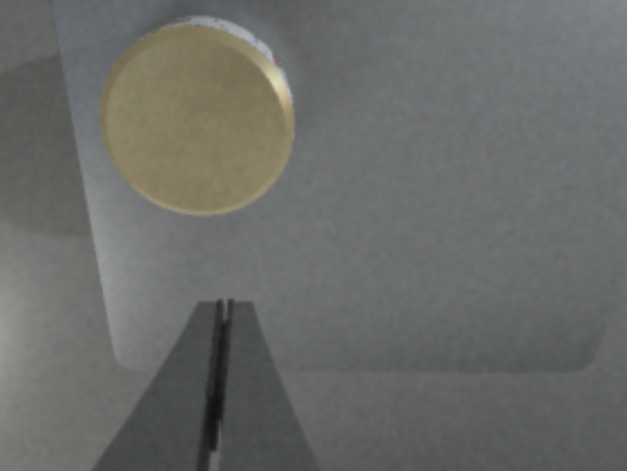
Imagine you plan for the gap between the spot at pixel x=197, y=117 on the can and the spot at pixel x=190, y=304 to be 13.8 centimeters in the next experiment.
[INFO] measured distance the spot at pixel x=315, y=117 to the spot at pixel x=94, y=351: 20.3 centimeters
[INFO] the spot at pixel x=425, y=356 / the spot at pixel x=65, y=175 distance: 24.2 centimeters
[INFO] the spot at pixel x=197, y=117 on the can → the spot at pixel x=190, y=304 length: 13.1 centimeters
